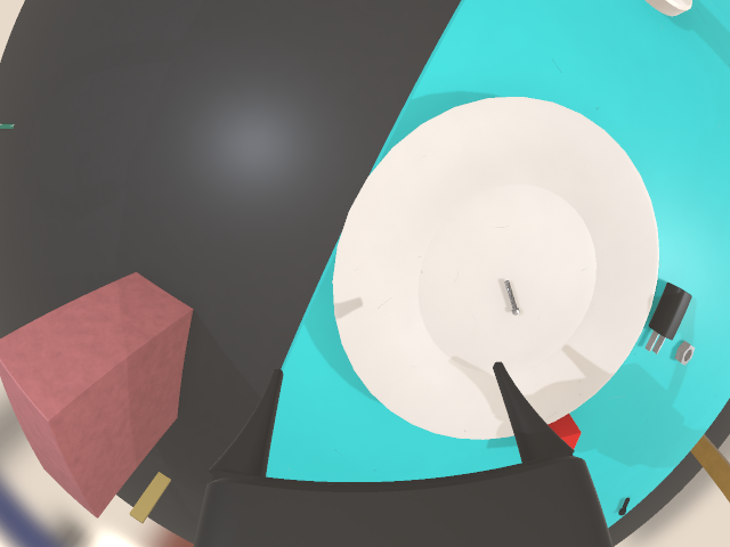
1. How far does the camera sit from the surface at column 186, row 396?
1438 millimetres
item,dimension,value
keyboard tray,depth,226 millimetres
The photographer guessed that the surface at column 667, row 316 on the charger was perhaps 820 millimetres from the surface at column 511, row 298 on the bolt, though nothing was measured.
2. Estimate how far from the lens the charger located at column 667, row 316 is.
147 millimetres
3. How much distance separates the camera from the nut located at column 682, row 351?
164 millimetres
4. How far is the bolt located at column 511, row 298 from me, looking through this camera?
165 millimetres
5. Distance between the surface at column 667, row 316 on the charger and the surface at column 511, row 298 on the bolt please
142 millimetres
